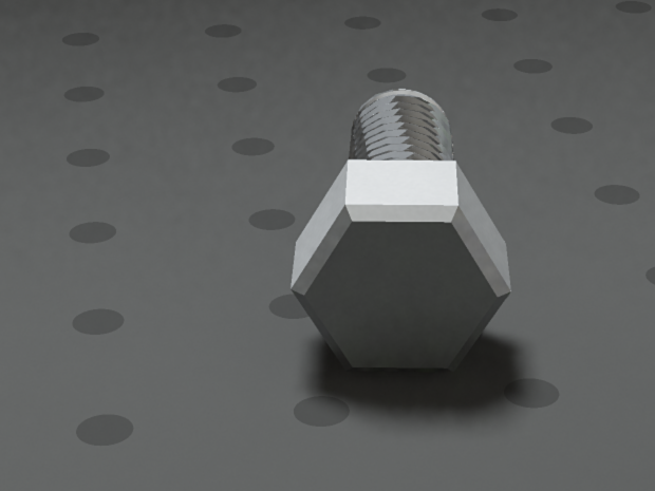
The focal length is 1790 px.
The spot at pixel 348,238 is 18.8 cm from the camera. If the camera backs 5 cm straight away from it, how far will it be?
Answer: 23.8 cm
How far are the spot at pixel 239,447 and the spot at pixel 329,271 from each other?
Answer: About 2.1 cm
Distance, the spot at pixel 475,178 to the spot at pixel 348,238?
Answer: About 5.6 cm
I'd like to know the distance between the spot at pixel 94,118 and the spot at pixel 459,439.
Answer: About 9.6 cm
